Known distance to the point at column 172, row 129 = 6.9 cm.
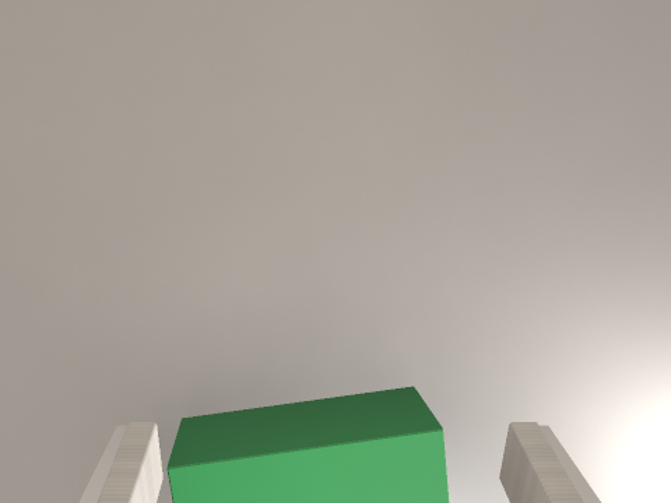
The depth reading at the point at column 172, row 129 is 6.9 cm.
